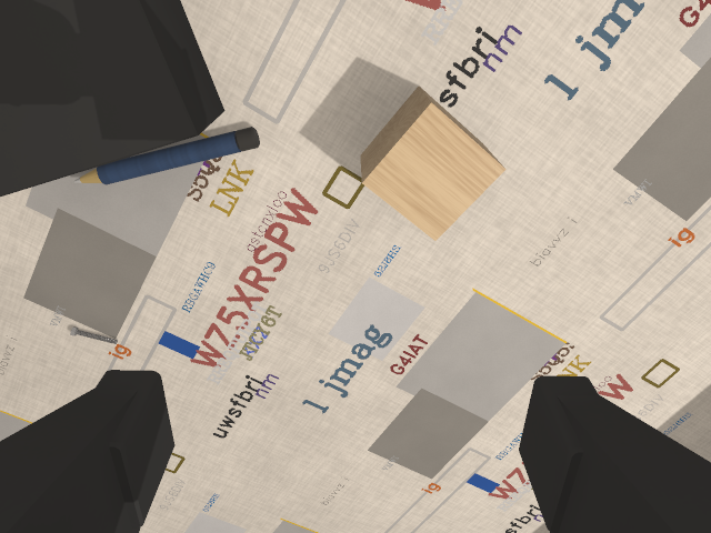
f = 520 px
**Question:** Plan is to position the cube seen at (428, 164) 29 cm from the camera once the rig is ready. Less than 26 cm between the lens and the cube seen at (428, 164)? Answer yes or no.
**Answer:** yes

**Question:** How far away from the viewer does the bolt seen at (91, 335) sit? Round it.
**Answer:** Somewhere near 29 cm.

